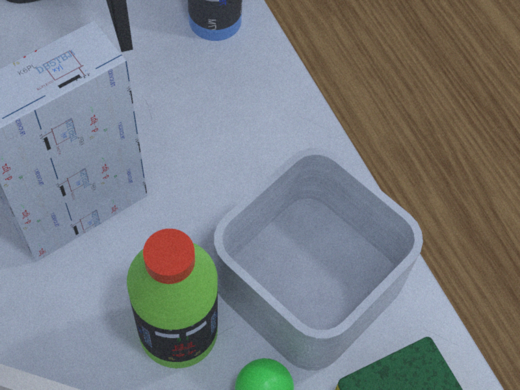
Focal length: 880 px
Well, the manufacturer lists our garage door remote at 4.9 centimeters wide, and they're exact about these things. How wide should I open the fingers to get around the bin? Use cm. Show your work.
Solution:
Distance from the camera ≈ 61.5 cm
Edge pixels: (249, 193), (378, 315)
Size in pixels = √((378 − 249)² + (315 − 193)²) = 178 px
Physical size = distance from the camera × size in pixels / focal length = 61.5 × 178 / 880 = 12.4 cm
